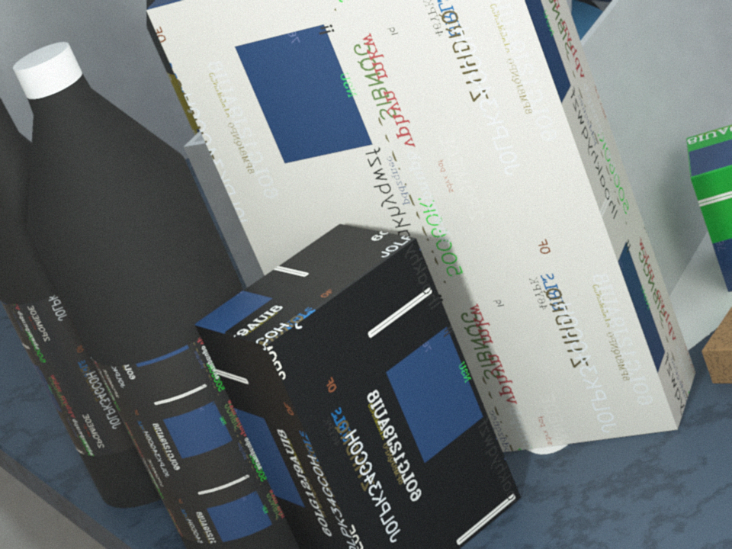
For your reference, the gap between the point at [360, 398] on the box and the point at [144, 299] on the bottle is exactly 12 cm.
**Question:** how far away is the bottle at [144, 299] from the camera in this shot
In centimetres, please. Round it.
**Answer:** 97 cm

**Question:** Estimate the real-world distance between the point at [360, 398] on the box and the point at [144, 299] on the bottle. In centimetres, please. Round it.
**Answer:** 12 cm

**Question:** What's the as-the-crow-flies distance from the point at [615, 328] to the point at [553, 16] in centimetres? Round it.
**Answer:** 17 cm

